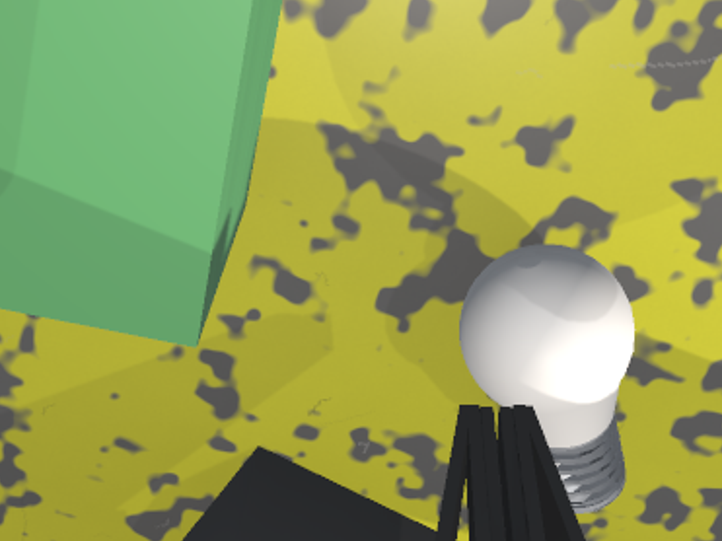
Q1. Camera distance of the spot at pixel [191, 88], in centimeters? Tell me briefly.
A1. 10 cm, roughly.

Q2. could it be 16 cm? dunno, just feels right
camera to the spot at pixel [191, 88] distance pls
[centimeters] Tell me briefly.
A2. About 10 cm from the camera.

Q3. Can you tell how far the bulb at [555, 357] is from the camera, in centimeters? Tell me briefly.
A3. Approximately 13.2 cm.

